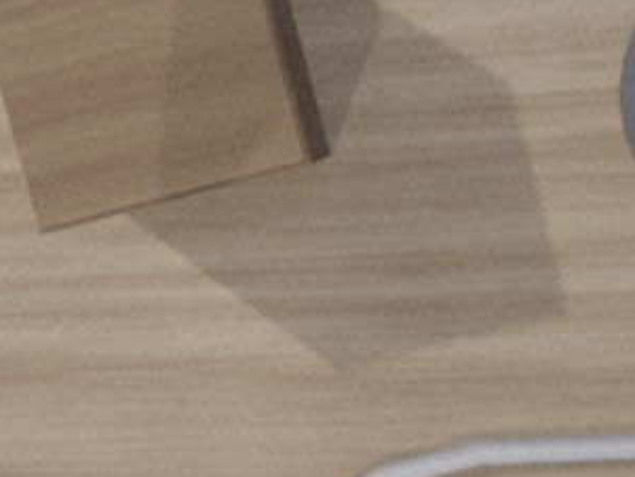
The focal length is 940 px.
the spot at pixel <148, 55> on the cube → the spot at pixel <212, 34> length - 1.2 centimetres
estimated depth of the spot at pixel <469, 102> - 22 centimetres
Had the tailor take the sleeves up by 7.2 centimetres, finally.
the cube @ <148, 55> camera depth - 17.1 centimetres
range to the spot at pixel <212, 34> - 17 centimetres
